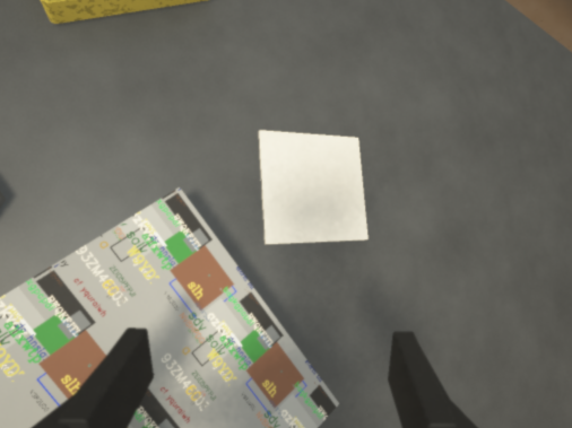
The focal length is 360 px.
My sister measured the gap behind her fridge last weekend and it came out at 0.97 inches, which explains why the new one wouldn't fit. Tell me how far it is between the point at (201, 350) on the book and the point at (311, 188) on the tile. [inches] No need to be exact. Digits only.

5

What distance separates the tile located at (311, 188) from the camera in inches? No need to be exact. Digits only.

10

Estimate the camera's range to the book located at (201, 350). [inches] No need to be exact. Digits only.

7

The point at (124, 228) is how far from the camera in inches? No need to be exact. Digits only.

7

